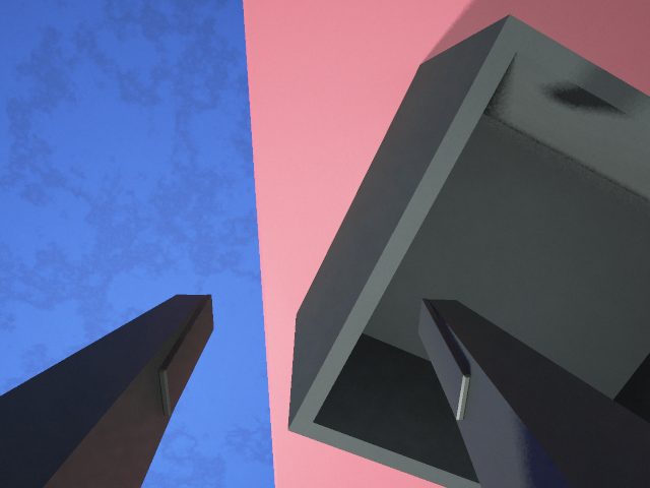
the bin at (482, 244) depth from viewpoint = 8.5 inches.
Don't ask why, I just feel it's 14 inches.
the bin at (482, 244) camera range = 8.5 inches.
